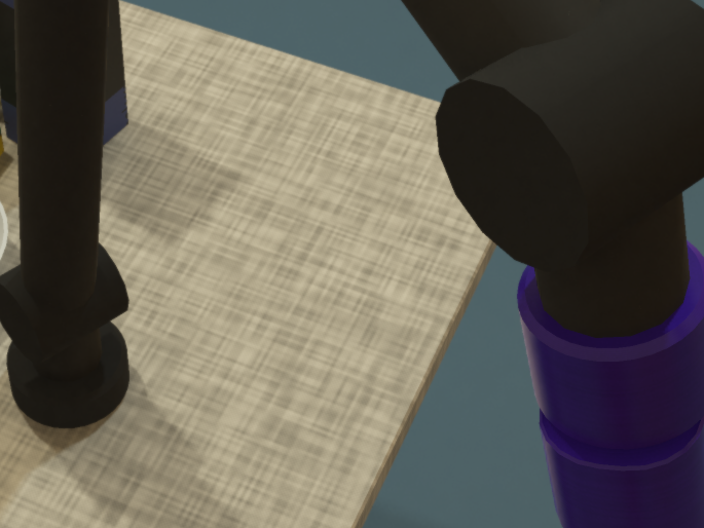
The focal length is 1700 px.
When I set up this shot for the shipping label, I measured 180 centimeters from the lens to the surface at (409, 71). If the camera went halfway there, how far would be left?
Going by the figure you gave, it's 90 centimeters.
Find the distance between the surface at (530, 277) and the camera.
Depth: 42.3 centimeters.
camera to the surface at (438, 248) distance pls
The camera is 95.3 centimeters from the surface at (438, 248).
